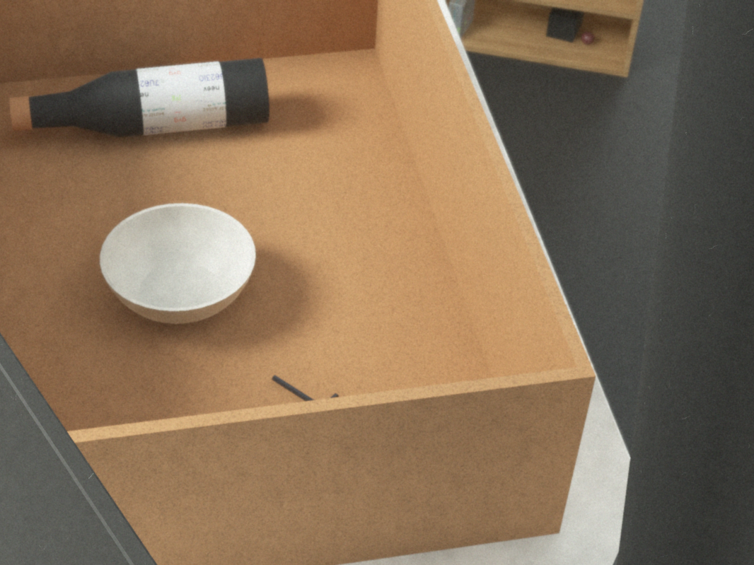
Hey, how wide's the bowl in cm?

12 cm

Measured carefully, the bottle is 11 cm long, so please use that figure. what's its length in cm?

11 cm

